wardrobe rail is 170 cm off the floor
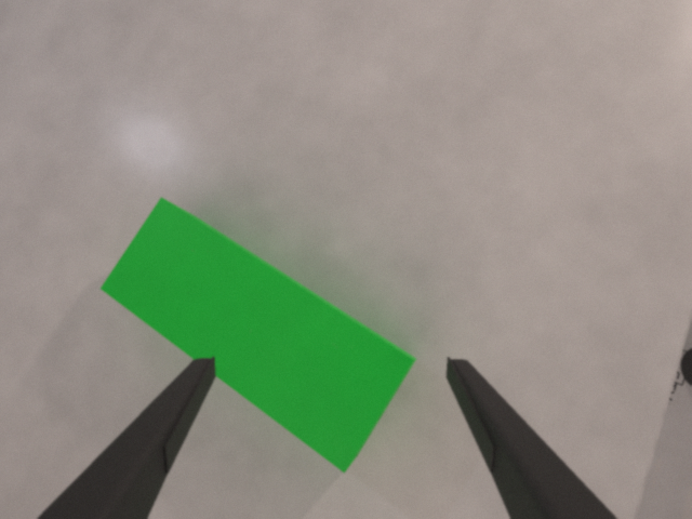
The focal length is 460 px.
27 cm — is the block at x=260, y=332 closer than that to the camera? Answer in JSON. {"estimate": true}
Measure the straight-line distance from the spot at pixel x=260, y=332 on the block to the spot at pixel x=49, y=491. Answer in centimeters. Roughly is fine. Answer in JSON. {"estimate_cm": 17}
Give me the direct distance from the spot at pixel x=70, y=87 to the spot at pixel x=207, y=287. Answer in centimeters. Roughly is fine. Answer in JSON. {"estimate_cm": 20}
